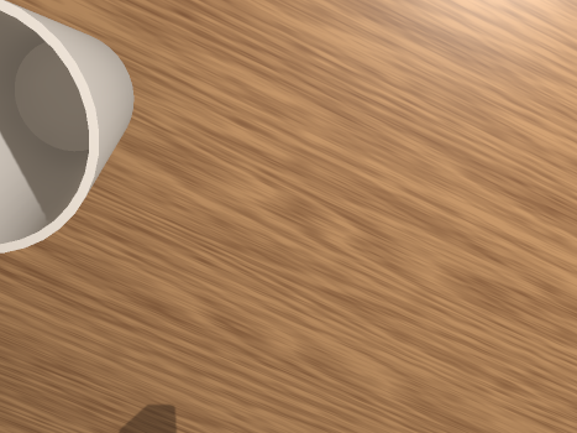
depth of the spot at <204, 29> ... 262 mm
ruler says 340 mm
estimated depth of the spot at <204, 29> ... 340 mm
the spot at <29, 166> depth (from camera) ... 321 mm
